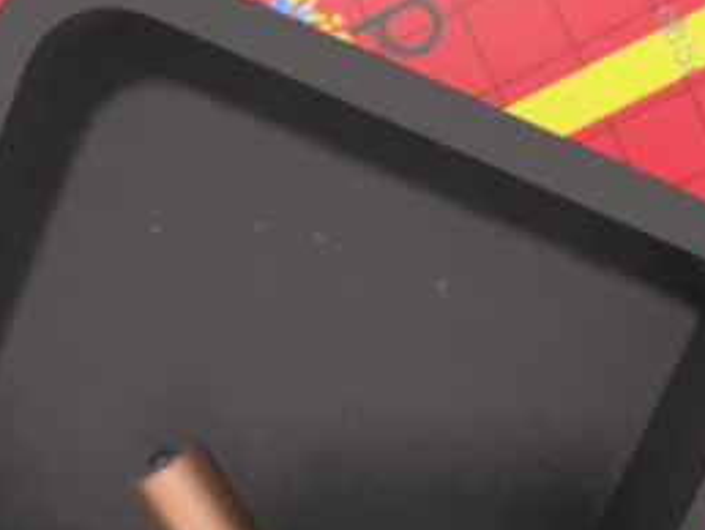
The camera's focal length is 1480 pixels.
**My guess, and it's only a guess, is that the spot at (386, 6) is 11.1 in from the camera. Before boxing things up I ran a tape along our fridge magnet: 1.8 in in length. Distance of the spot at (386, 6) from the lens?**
Close to 10 in.

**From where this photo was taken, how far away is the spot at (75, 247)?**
Roughly 10.1 in.

